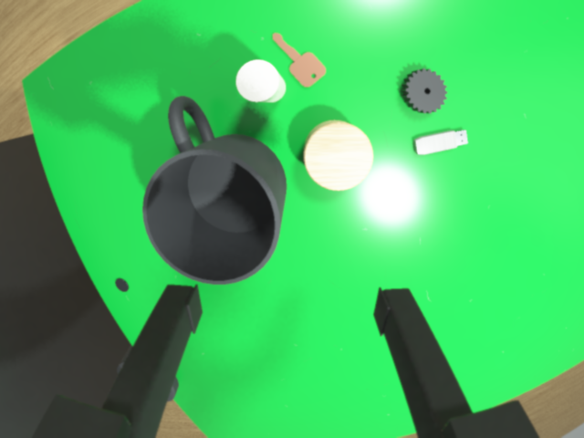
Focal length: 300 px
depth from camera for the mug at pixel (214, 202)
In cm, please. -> 25.4 centimeters
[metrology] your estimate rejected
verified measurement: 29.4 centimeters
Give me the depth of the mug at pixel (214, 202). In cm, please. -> 29.4 centimeters
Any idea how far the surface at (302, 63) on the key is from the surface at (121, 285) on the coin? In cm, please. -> 33.5 centimeters
